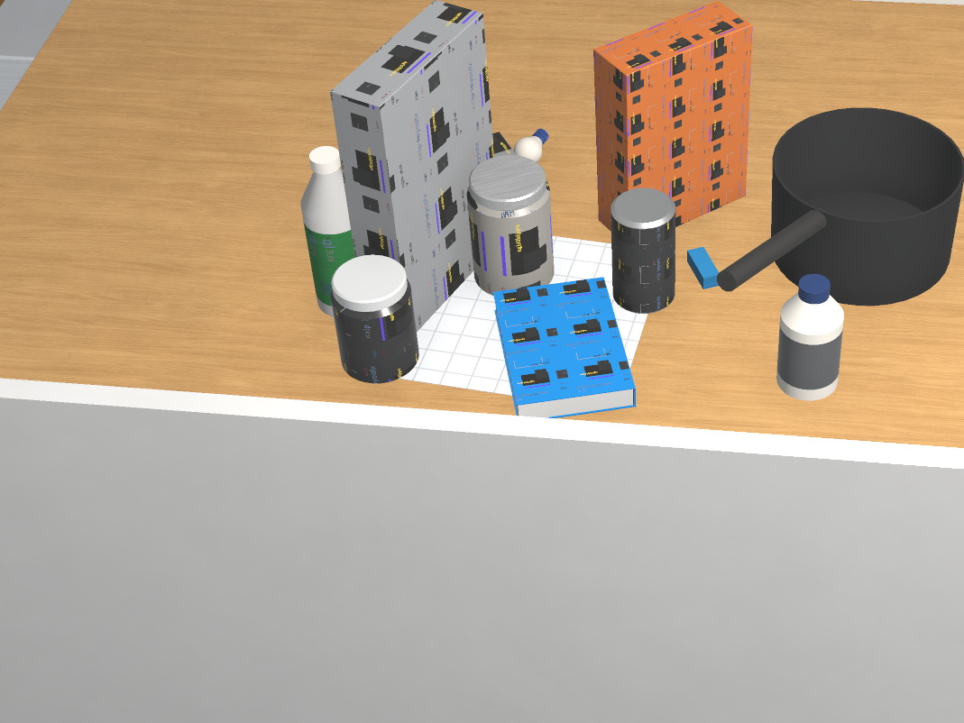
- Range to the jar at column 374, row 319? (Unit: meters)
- 1.72 meters
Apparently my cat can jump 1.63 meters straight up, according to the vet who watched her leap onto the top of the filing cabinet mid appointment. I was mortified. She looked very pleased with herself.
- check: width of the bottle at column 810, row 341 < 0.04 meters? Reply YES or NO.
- NO
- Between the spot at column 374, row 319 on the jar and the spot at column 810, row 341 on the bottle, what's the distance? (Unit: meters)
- 0.42 meters
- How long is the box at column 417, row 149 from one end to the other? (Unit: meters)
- 0.31 meters
